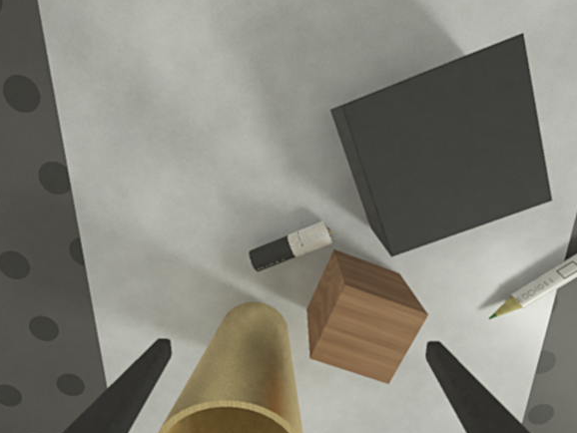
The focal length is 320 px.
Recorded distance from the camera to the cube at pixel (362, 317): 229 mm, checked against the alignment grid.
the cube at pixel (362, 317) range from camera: 229 mm
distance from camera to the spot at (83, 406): 339 mm
